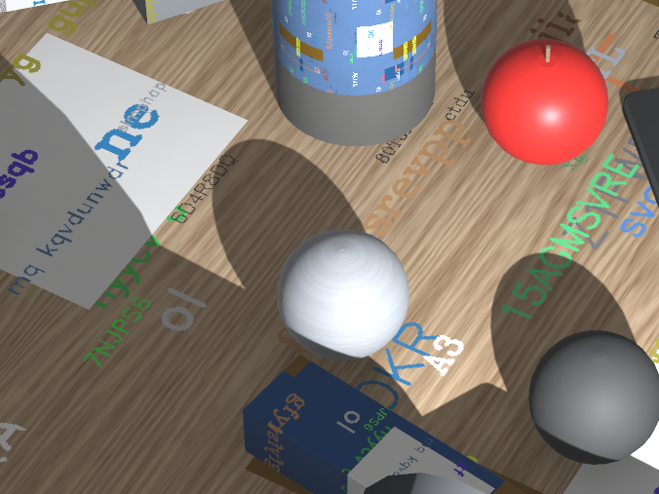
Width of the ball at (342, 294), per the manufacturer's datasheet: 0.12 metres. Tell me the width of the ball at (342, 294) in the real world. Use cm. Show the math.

Real size = 12.0 cm (from the question)
So the width is 12.0 cm.
